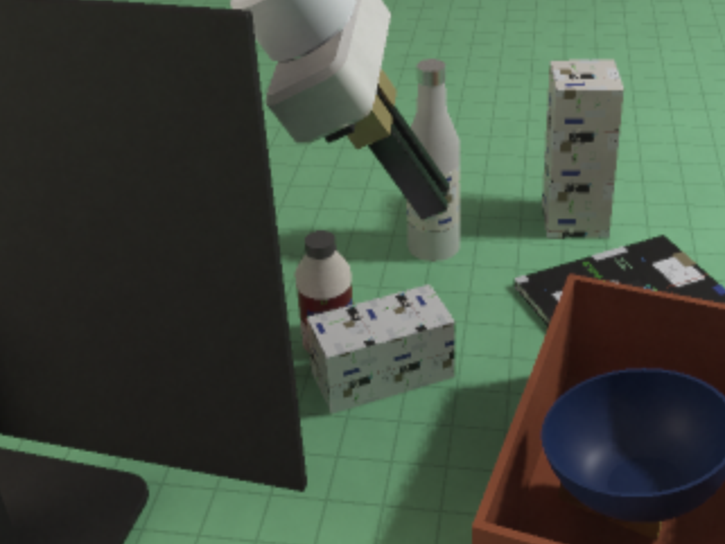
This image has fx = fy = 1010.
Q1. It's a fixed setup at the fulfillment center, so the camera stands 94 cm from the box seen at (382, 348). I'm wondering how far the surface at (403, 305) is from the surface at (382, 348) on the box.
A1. 5.5 cm.

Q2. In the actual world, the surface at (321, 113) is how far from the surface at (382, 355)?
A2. 39.6 cm.

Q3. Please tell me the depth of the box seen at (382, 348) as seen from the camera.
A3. 94 cm.

